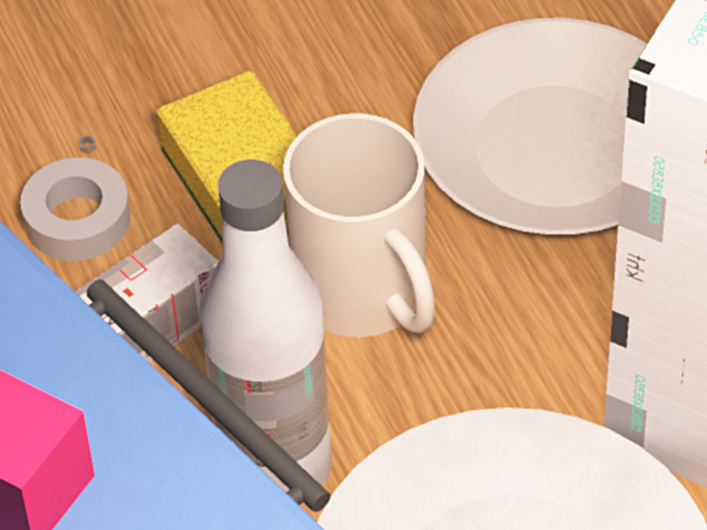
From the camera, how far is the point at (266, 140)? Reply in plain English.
The depth of the point at (266, 140) is 1587 millimetres.
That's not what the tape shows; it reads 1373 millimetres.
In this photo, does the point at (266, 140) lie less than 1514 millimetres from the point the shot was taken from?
yes
